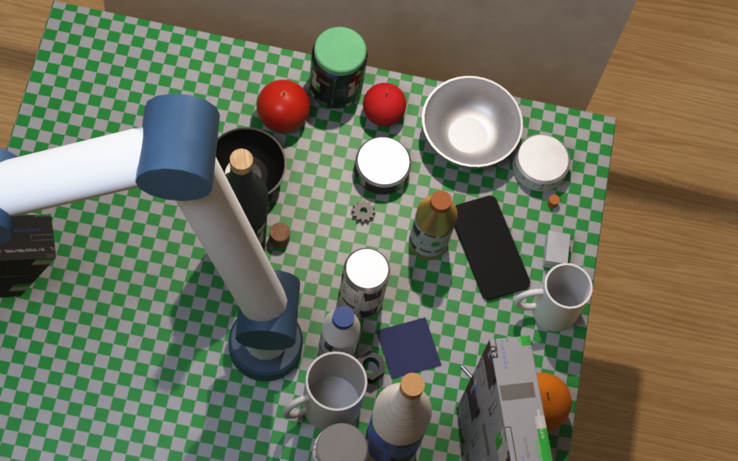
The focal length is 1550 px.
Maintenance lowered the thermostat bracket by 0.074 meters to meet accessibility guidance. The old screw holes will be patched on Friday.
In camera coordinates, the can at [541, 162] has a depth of 2.36 meters.
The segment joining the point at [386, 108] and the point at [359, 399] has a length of 0.48 meters.
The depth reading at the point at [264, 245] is 2.28 meters.
